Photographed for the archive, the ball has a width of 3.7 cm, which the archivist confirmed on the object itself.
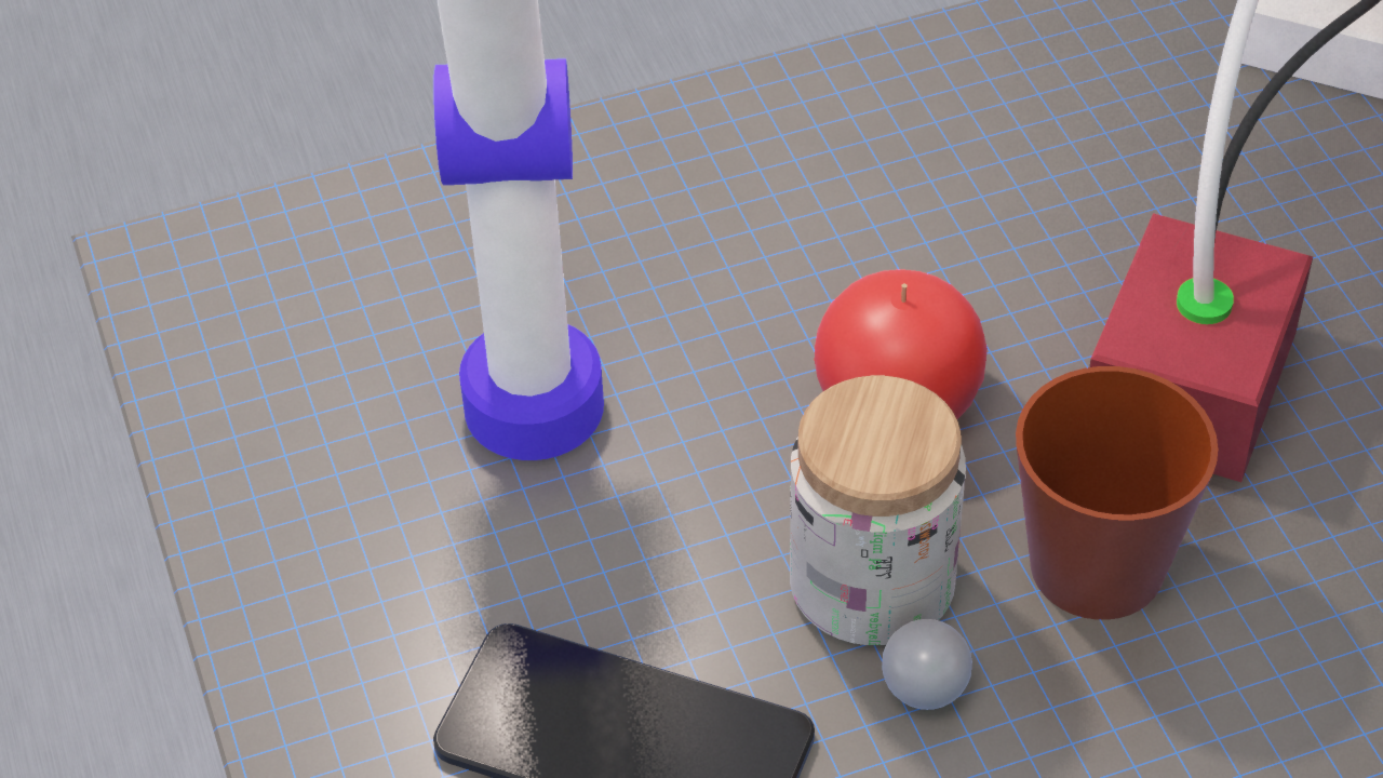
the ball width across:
3.7 cm
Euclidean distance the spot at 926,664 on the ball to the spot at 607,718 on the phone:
13.4 cm
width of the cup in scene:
7.6 cm
